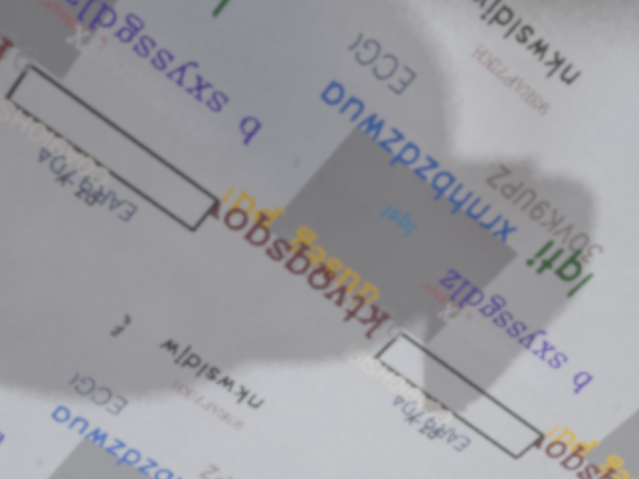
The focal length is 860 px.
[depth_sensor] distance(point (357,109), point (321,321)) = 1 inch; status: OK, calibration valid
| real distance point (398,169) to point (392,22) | 0.6 inches |
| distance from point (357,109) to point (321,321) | 1 inch |
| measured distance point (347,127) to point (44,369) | 1.8 inches |
